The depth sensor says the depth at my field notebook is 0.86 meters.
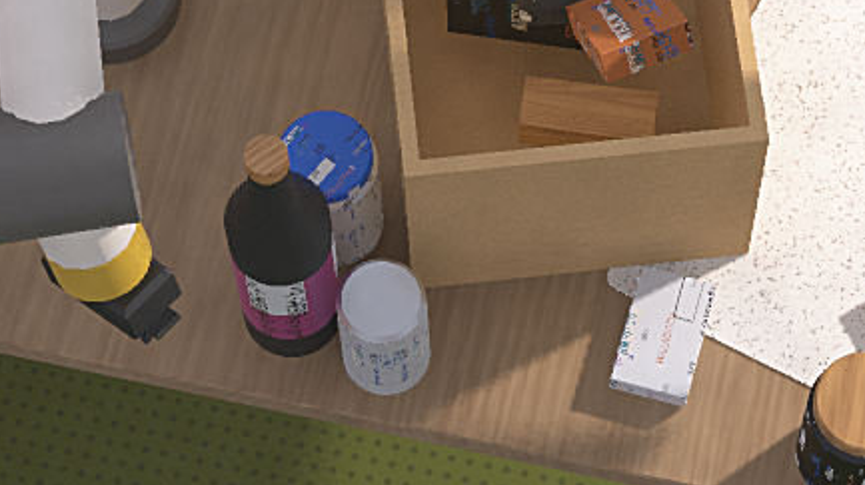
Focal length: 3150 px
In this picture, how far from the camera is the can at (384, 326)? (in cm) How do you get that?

Real span ≈ 6.2 cm
Endpoints: (340, 330), (425, 324)
Span in pixels = √((425 − 340)² + (330 − 324)²) = 85 px
Distance = focal length × real span / span in pixels = 3150 × 6.2 / 85 = 229.8 cm
